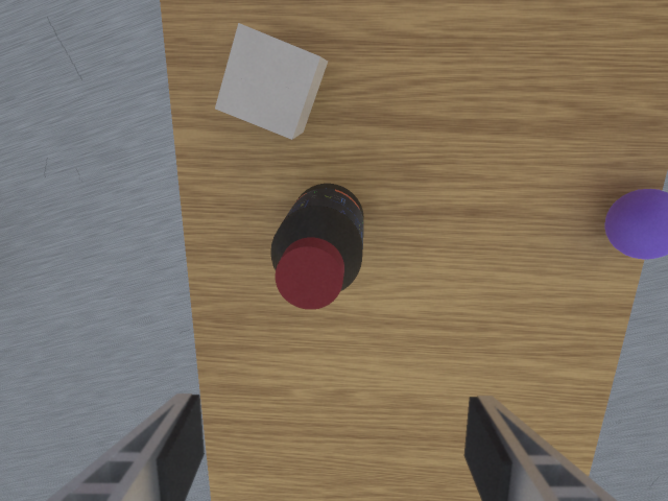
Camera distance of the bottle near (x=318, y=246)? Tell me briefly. Estimated at 0.198 metres.
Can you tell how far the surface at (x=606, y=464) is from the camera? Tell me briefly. I'd say 0.344 metres.
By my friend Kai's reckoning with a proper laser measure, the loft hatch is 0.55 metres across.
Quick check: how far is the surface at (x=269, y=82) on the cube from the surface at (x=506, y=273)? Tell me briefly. They're about 0.187 metres apart.
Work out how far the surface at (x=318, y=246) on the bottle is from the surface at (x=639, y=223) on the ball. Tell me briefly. About 0.176 metres apart.
